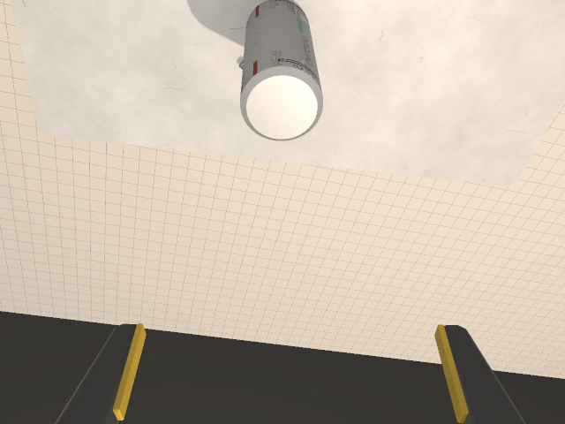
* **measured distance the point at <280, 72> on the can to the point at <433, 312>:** 49 cm
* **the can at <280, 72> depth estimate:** 29 cm
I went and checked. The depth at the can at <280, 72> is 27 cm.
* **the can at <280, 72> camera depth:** 27 cm
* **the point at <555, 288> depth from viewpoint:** 60 cm
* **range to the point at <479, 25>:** 38 cm
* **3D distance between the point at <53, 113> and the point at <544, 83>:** 42 cm
